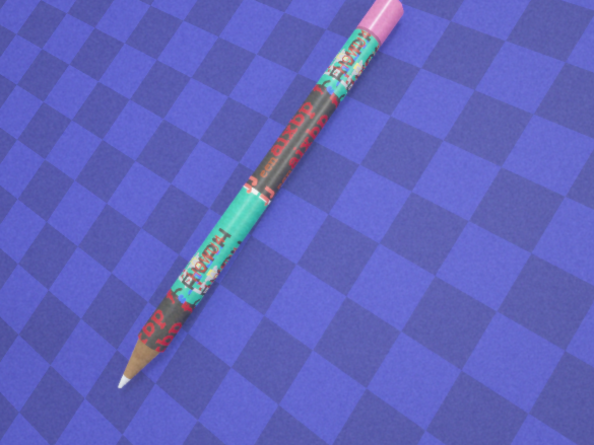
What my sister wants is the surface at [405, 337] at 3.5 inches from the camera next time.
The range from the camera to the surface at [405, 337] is 4.9 inches.
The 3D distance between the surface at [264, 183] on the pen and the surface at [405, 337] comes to 2.2 inches.
